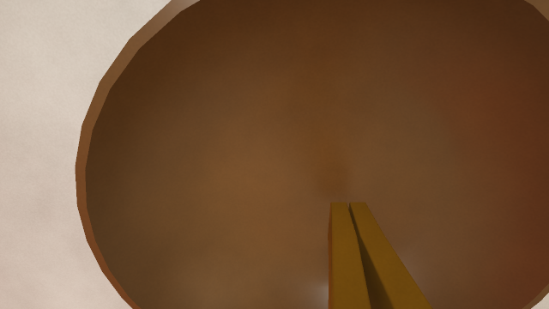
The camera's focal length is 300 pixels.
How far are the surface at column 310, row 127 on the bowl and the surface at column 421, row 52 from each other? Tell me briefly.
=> Roughly 0.045 m.
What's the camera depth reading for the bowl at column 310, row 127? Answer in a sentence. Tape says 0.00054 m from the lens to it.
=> That 0.00054 m doesn't fit this picture. I'd estimate 0.116 m.
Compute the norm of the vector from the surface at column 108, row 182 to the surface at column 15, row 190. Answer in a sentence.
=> It comes to 0.075 m.
